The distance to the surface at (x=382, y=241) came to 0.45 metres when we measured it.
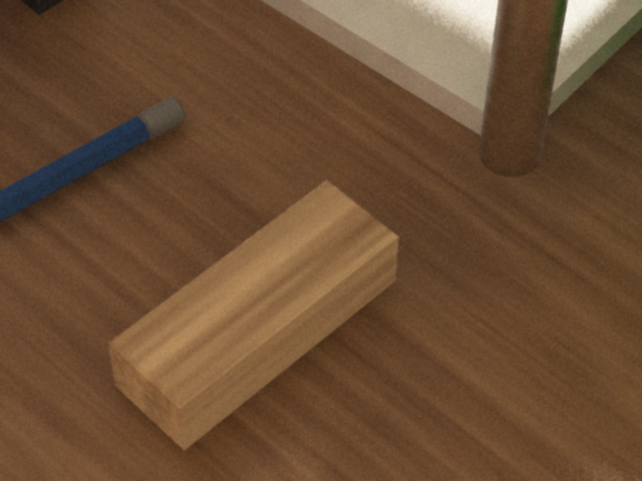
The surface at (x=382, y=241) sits 0.45 metres from the camera.
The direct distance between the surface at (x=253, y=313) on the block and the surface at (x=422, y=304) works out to 0.06 metres.
